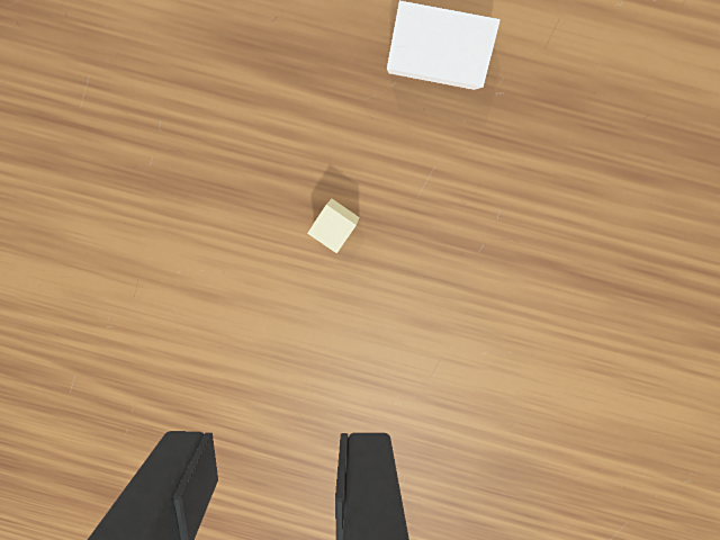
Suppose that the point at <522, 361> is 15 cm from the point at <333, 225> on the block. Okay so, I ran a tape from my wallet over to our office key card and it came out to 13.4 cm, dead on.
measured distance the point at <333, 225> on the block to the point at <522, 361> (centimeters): 15
